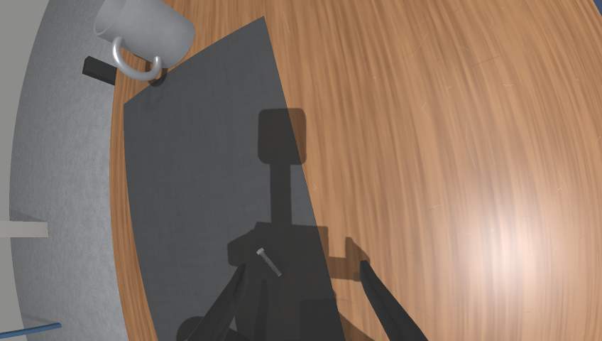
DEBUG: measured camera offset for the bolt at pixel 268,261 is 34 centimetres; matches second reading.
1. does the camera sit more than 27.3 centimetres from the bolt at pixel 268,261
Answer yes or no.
yes
